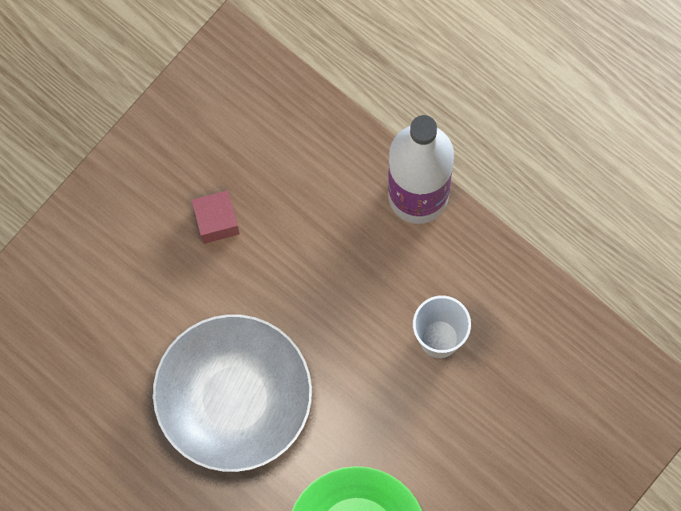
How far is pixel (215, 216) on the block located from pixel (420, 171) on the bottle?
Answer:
0.3 m
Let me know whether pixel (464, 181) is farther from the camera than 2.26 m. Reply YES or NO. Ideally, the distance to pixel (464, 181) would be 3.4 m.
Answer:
YES
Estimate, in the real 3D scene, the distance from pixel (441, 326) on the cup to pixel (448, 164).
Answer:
0.25 m
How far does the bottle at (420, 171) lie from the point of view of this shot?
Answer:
2.51 m
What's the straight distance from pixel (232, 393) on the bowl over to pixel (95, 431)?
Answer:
0.17 m
